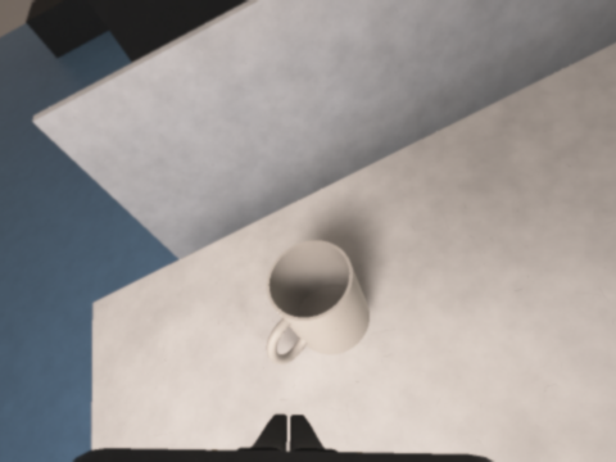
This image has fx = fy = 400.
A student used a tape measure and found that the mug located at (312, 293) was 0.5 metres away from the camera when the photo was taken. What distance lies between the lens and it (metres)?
0.5
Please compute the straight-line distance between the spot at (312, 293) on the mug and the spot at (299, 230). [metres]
0.106
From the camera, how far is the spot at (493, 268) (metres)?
0.458
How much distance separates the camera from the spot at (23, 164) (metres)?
2.277
